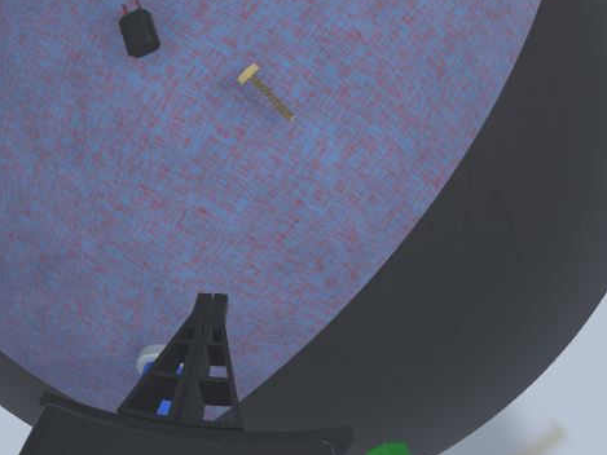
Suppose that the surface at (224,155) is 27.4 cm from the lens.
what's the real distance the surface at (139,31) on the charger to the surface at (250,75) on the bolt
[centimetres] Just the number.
11.4

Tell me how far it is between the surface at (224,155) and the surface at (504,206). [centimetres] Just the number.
166.2

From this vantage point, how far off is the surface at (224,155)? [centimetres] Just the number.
27.4

